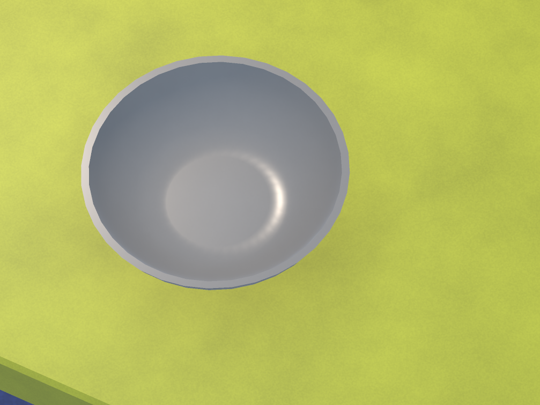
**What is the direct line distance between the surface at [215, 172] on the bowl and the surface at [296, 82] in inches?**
I'd say 1.9 in.

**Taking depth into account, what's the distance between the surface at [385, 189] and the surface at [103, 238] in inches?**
About 4.4 in.

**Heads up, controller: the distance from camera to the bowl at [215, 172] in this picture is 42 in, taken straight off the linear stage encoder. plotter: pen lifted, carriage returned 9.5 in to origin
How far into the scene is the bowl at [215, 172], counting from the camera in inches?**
That's 42 in.

